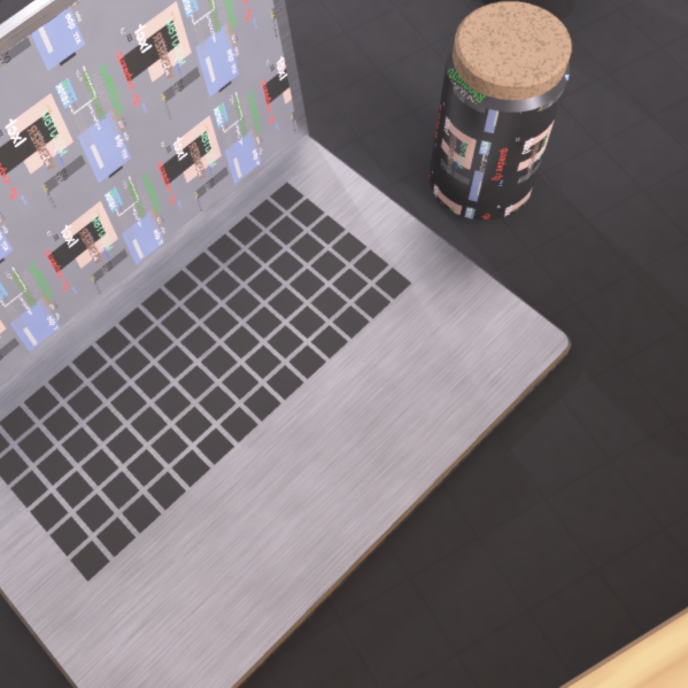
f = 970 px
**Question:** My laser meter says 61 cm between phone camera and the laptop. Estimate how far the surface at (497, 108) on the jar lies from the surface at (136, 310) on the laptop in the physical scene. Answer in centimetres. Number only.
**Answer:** 25

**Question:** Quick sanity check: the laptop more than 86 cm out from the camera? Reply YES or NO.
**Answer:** NO.

